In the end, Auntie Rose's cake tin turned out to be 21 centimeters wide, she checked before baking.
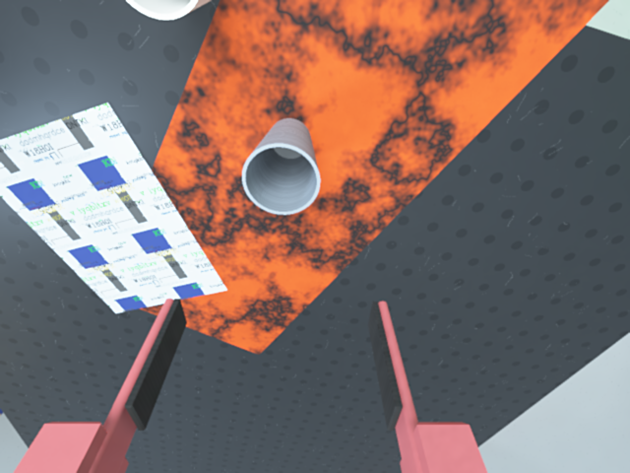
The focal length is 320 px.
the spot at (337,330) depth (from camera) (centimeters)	57
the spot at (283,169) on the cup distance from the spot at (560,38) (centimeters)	30
